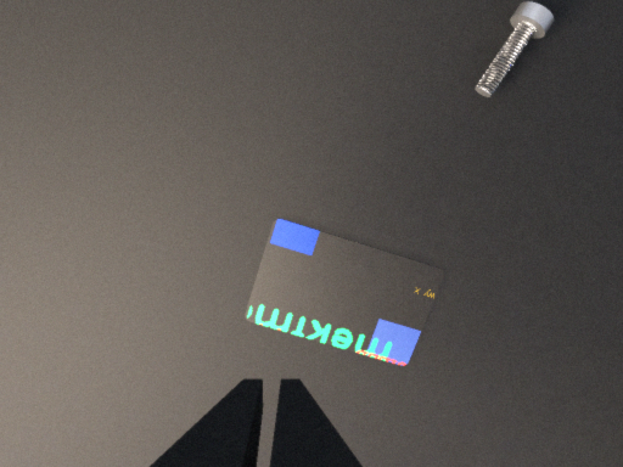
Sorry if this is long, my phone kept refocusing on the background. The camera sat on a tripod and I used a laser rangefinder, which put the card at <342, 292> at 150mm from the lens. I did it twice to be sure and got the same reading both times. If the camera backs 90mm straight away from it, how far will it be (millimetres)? 240mm
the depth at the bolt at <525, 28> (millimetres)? 125mm
